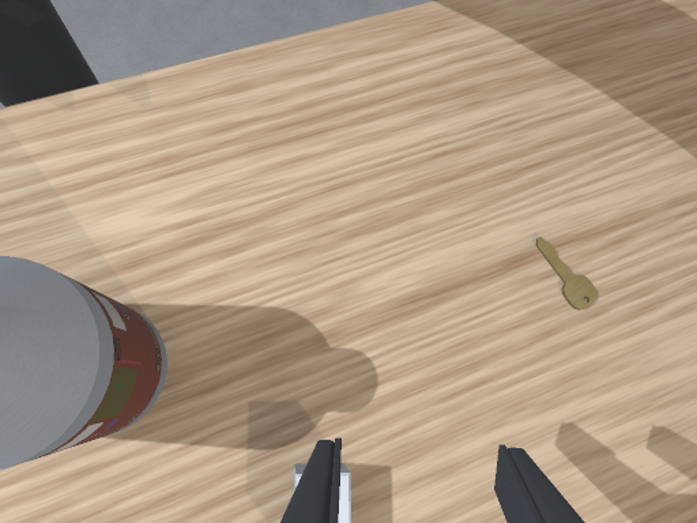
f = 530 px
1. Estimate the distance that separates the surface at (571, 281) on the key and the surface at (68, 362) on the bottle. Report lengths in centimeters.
27.5cm.
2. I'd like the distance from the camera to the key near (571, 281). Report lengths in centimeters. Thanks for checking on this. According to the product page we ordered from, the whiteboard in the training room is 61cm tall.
32.3cm.
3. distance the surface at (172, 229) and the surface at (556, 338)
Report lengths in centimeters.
23.5cm.
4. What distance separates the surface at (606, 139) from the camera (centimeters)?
35.3cm.
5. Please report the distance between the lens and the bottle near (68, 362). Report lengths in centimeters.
16.5cm.
